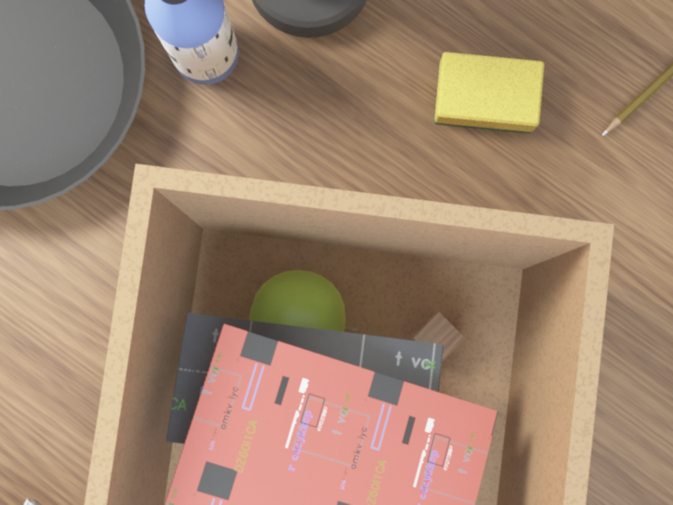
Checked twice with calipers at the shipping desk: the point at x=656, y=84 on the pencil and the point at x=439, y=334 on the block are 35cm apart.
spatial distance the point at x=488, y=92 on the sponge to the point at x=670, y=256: 25.4cm
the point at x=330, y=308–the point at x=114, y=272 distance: 24.4cm
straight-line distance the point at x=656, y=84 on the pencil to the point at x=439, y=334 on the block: 35cm
